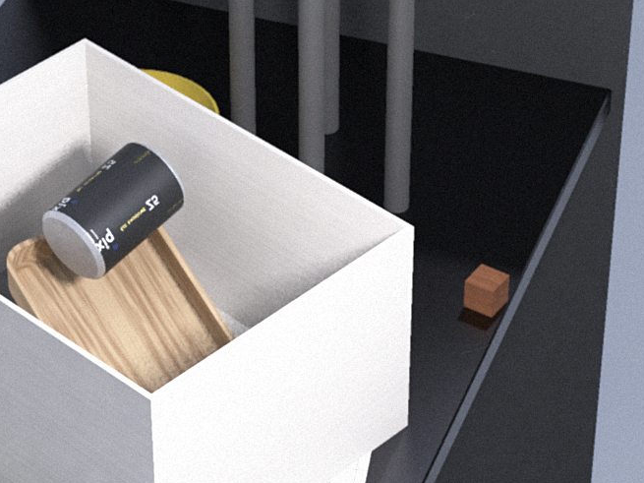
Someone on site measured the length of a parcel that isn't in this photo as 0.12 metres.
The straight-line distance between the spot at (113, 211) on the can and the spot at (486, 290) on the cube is 0.37 metres.
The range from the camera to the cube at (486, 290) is 2.57 metres.
